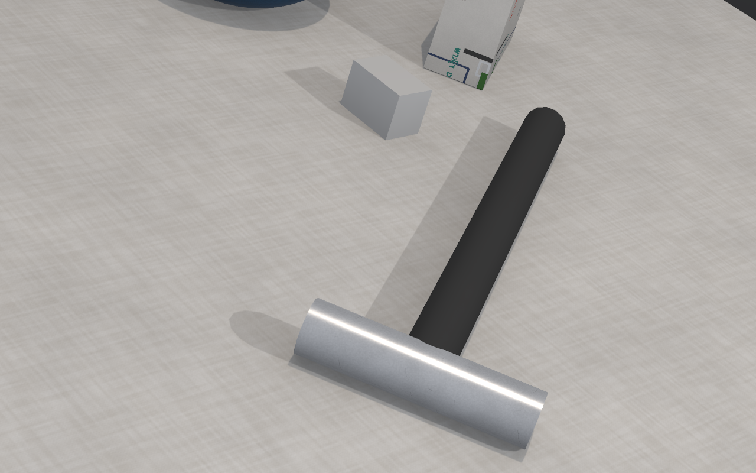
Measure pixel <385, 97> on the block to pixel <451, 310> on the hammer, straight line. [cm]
20.3

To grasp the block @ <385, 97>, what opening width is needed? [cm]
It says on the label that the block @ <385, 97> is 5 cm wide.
5

